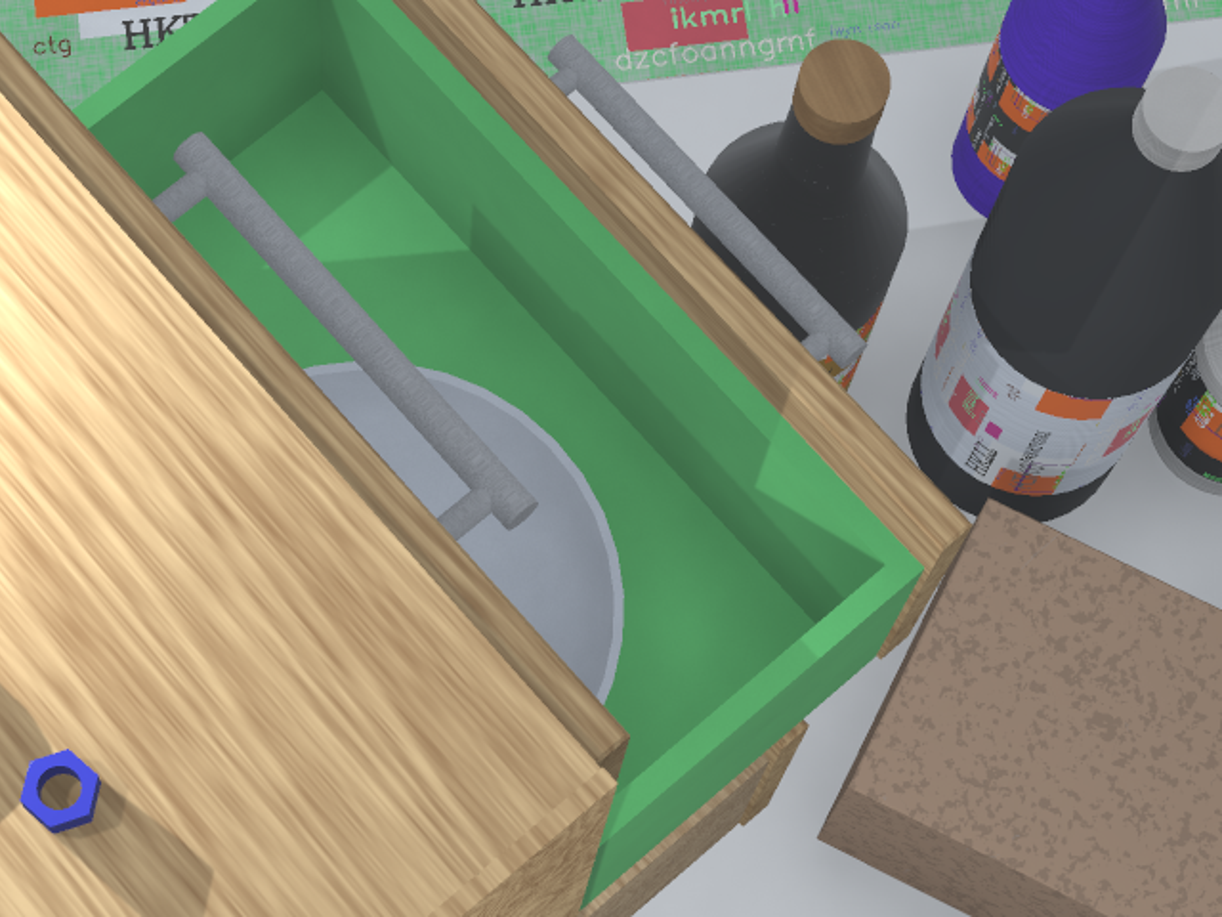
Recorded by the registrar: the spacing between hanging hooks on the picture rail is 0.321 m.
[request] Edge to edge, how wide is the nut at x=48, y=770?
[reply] about 0.018 m
